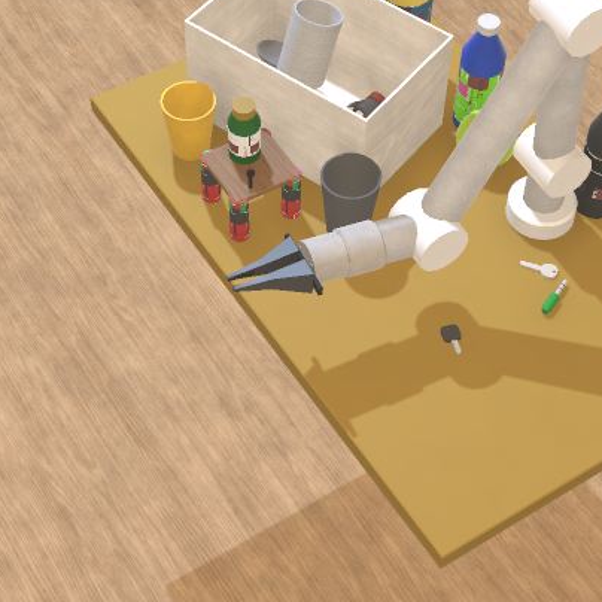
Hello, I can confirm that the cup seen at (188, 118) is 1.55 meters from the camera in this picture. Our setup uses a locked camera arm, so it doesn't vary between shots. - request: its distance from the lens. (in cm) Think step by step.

Distance = 155.0 cm, as given
So the depth is 155.0 cm.
